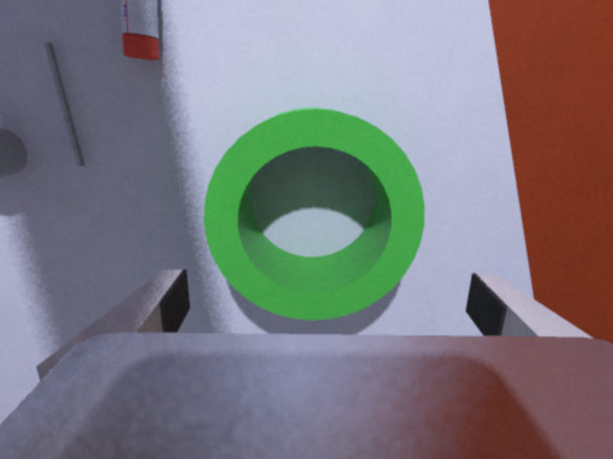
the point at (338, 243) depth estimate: 9.5 inches
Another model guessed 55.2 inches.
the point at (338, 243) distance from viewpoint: 9.5 inches
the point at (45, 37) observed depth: 8 inches
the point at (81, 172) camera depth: 8.9 inches
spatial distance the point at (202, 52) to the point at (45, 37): 3.2 inches
